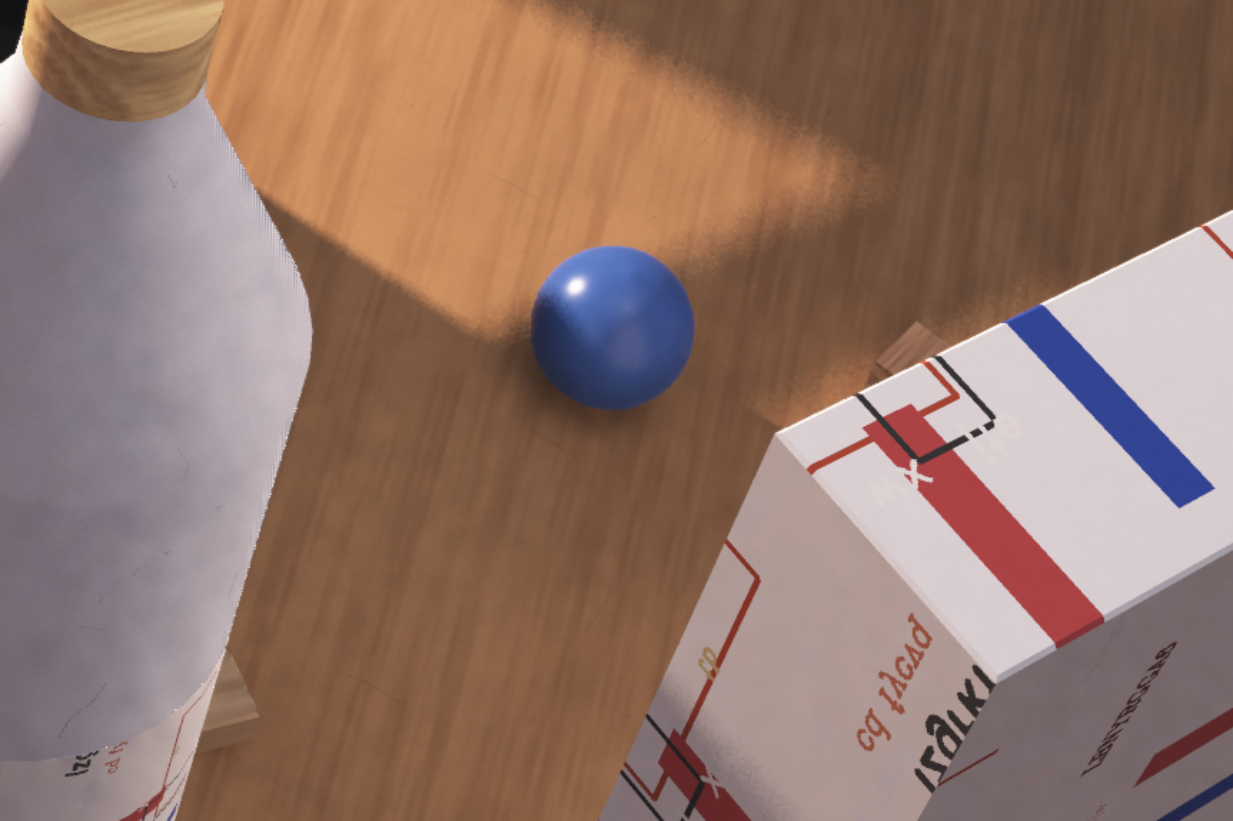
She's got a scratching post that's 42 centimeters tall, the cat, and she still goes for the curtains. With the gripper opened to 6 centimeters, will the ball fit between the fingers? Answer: yes
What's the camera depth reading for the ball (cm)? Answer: roughly 94 centimeters
